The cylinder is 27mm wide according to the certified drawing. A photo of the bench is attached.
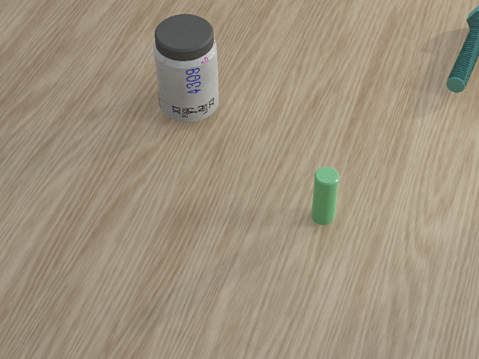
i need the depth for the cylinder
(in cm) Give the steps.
Actual span = 2.7 cm (given)
Edge pixels: (313, 194), (336, 197)
Span in the image = √((336 − 313)² + (197 − 194)²) = 23 px
Focal length ≈ 880 px
Distance from the camera = focal length × actual span ÷ span in the image = 880 × 2.7 ÷ 23 = 103.3 cm
